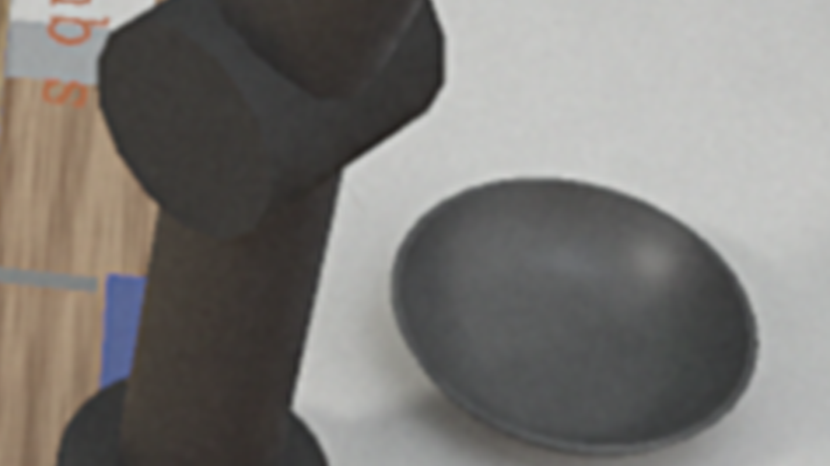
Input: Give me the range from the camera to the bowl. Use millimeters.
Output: 1032 mm
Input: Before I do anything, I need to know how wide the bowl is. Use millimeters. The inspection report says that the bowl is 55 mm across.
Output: 55 mm
